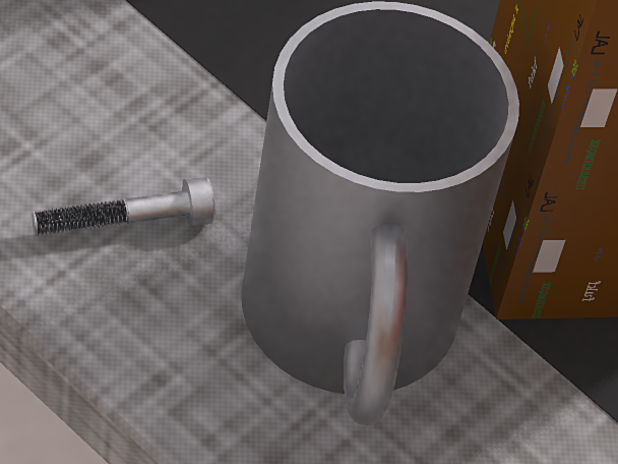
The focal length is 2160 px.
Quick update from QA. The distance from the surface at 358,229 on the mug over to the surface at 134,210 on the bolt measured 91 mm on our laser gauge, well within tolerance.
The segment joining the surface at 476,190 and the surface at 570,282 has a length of 73 mm.
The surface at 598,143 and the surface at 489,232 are 69 mm apart.
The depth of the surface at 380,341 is 481 mm.
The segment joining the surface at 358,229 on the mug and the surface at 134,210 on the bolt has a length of 91 mm.
